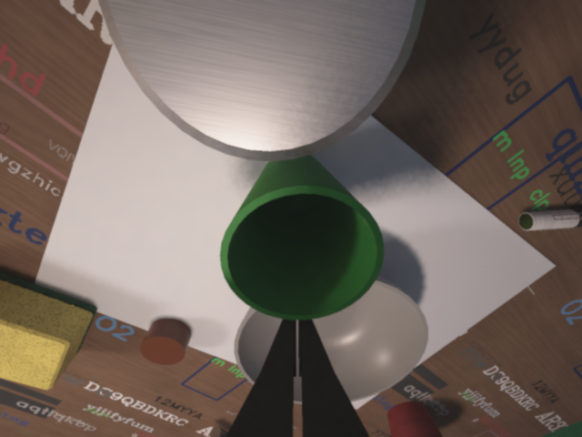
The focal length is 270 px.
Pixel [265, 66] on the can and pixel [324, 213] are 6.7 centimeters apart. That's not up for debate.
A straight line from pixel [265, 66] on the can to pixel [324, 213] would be 6.7 centimeters long.
